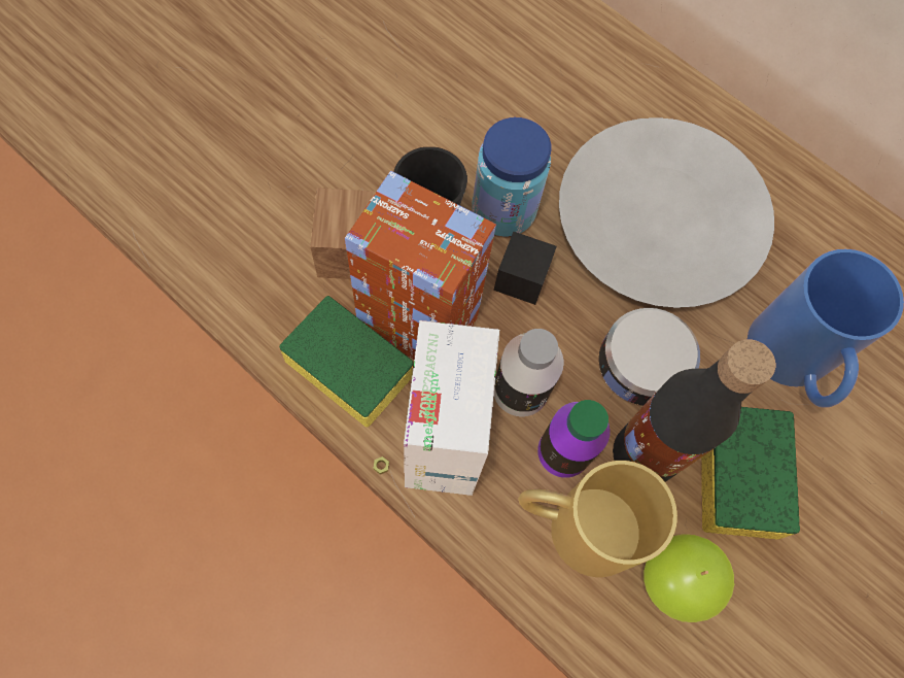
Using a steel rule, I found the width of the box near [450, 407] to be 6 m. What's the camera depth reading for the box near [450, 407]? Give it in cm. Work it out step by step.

6 m can't be right, so I'll go by the picture.
Actual size ≈ 5.8 cm
Opposite edges: (409, 403), (491, 413)
Apparent size = sqrt((491 - 409)^2 + (413 - 403)^2) = 83 px
Focal length ≈ 800 px
Depth = focal length * actual size / apparent size = 800 * 5.8 / 83 = 55.9 cm
